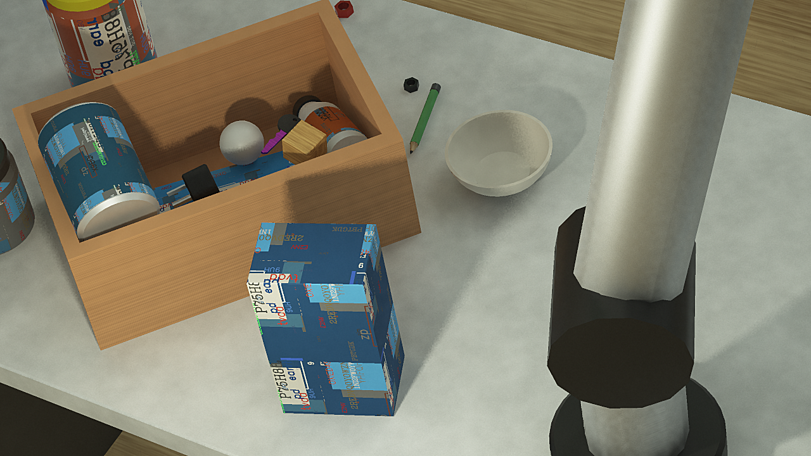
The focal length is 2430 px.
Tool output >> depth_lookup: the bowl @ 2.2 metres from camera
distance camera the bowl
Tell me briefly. That's given as 2.2 metres.
